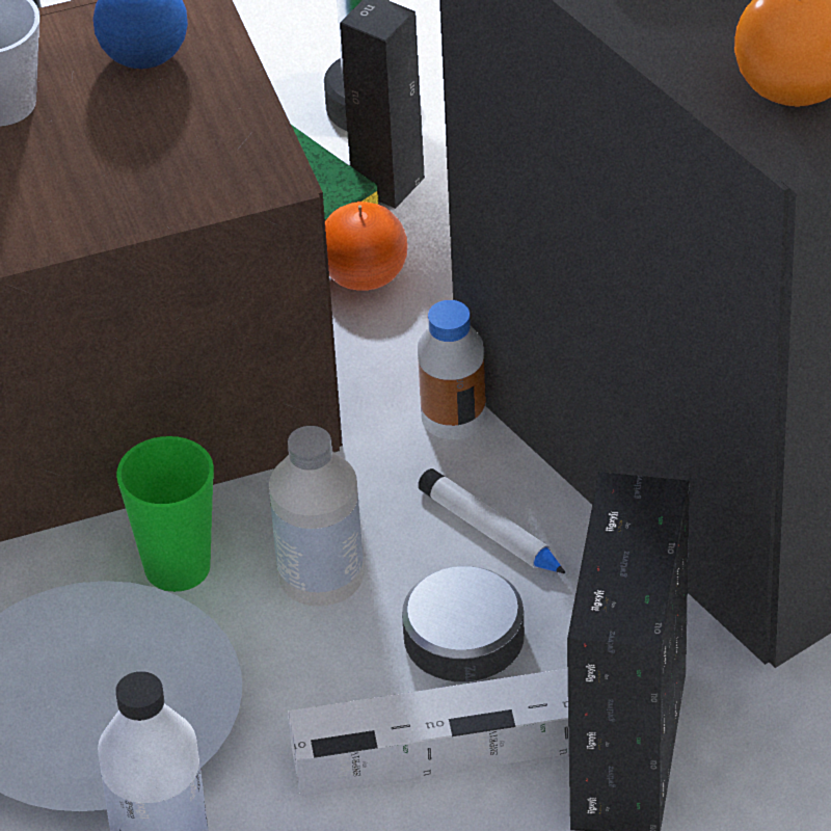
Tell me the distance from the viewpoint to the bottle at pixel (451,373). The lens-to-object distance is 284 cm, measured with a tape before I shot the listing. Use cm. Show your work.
Distance ~ 284.0 cm (given)
No estimate is needed, so the answer is 284.0 cm.
